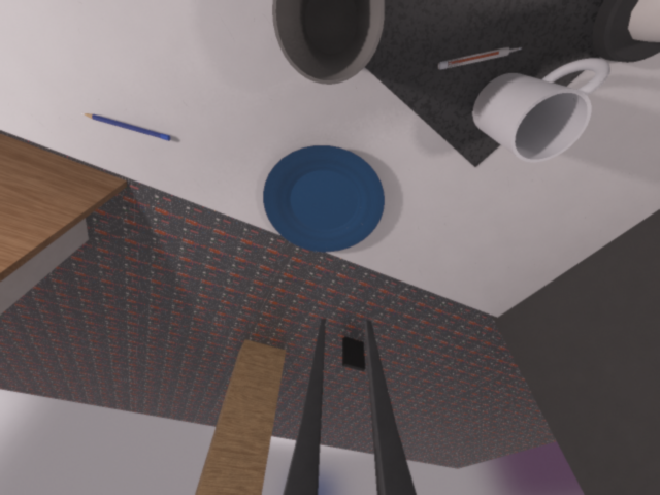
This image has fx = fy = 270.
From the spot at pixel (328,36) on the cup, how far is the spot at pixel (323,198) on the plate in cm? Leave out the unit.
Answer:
20.2
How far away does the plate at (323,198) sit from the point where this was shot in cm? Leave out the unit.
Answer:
42.3
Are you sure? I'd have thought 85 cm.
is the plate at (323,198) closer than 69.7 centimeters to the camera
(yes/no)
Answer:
Yes.
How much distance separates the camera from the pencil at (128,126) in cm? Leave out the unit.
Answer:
35.8
